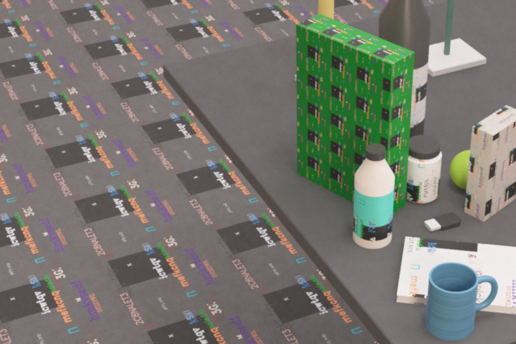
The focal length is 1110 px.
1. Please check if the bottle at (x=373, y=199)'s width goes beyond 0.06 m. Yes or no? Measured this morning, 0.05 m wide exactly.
No
